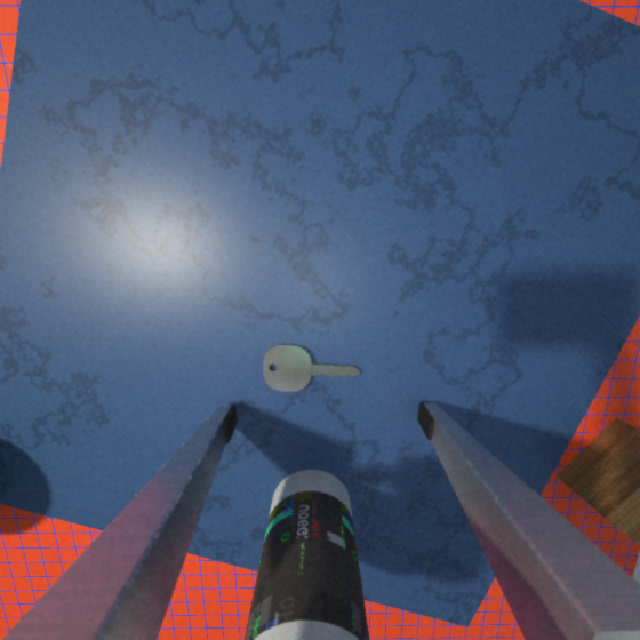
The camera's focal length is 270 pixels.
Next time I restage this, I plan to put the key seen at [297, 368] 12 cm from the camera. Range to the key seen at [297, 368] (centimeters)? 13.7
